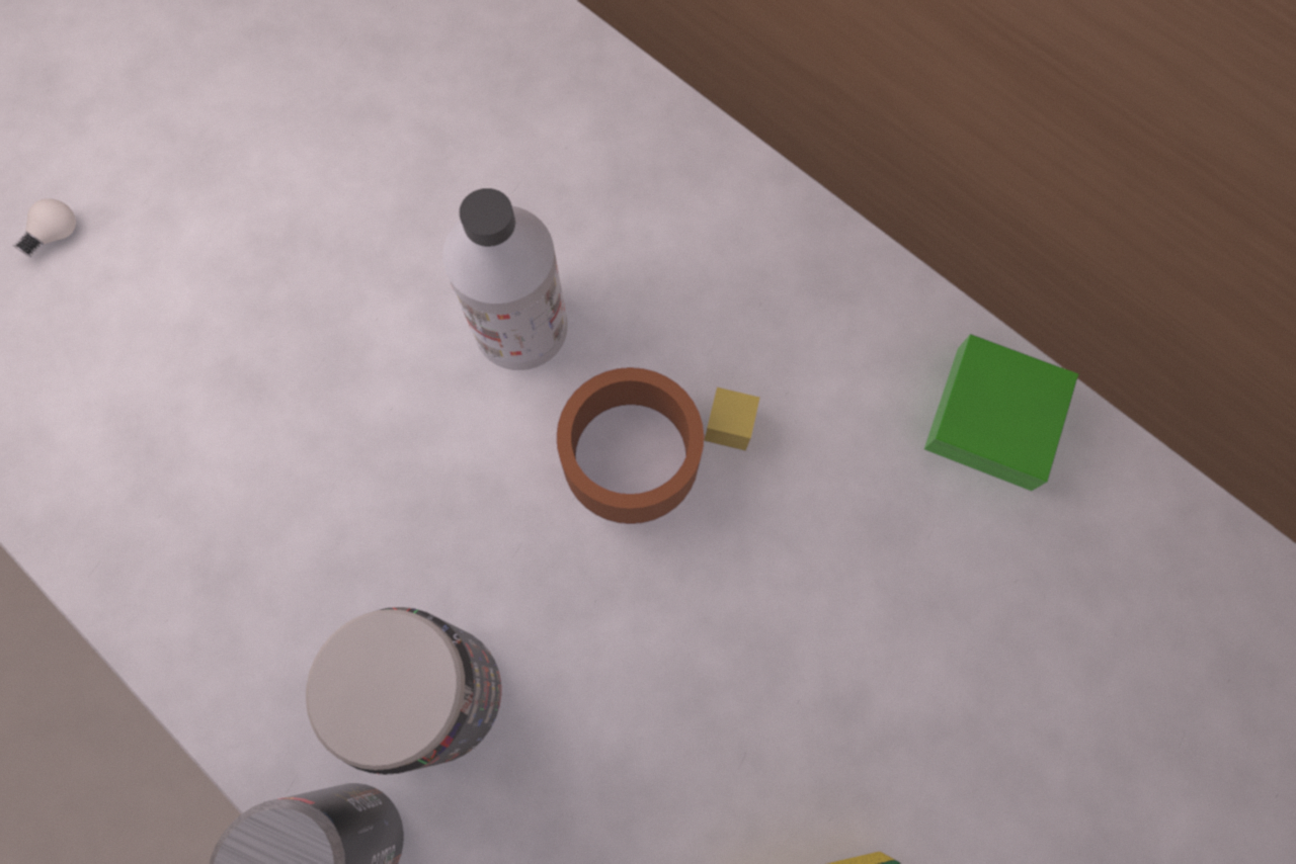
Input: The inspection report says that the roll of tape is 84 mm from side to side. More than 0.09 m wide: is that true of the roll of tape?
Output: no
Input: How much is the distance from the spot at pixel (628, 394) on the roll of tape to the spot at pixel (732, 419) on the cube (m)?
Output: 0.066 m
